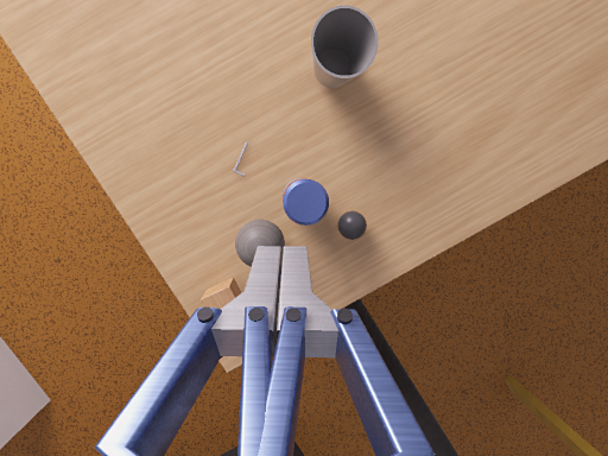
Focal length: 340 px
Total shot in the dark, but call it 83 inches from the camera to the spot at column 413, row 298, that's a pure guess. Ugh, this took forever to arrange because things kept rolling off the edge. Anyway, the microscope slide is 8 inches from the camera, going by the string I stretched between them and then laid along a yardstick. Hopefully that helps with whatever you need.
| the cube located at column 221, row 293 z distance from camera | 19 inches |
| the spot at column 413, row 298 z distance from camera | 60 inches |
